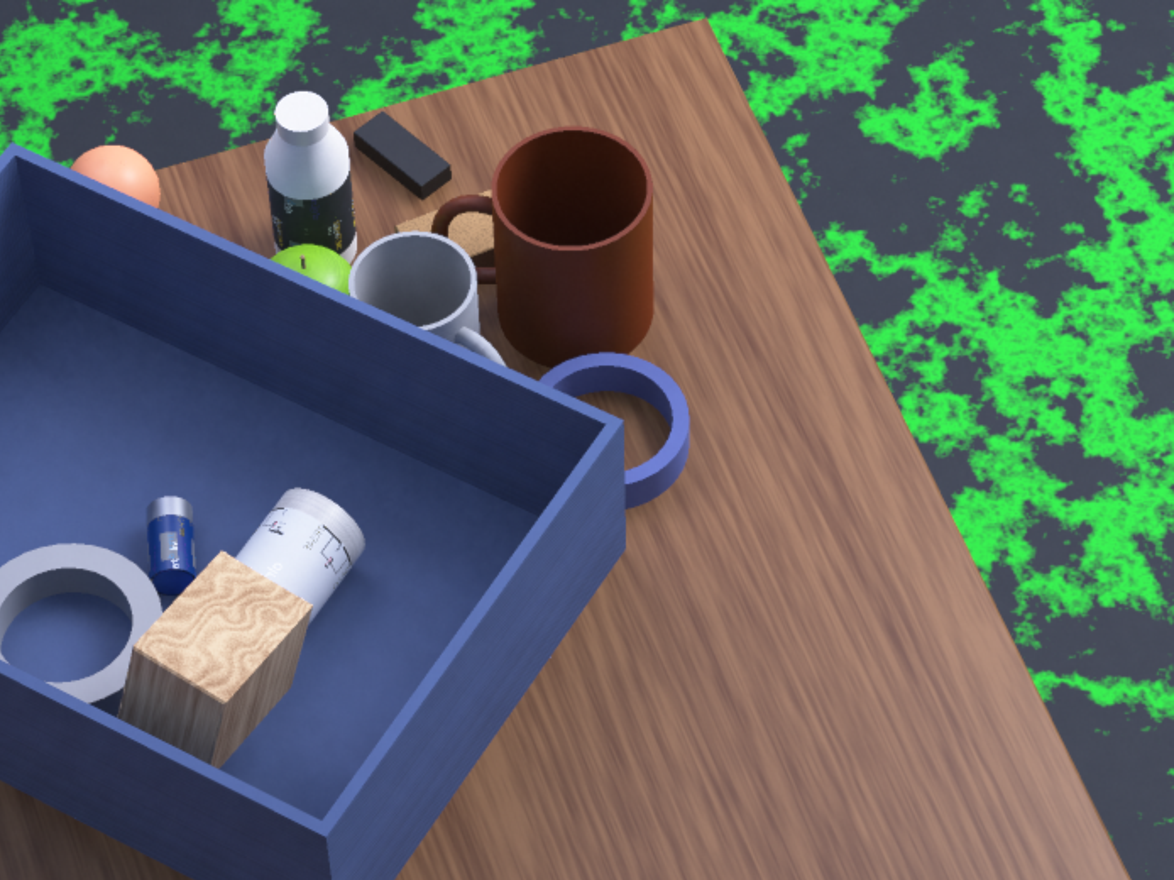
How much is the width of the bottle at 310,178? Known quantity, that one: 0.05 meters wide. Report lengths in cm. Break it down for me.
True span ≈ 5.0 cm (as stated)
No estimate is needed, so the answer is 5.0 cm.
